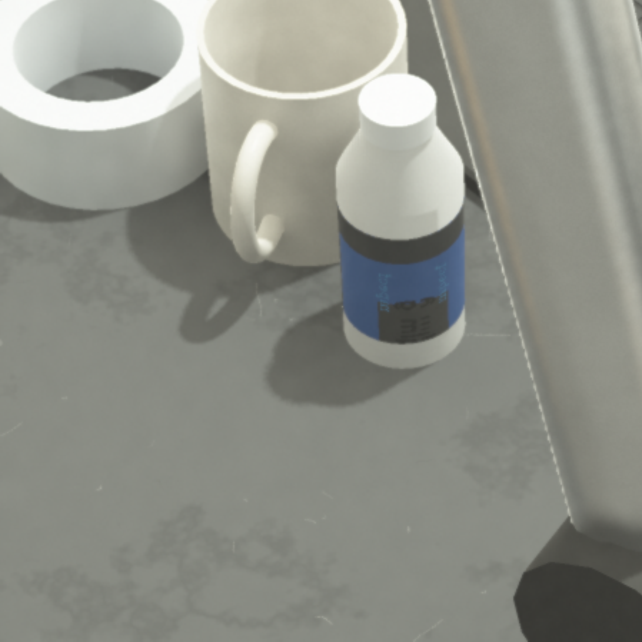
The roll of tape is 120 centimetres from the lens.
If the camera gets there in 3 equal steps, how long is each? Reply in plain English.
It works out to 40 centimetres.
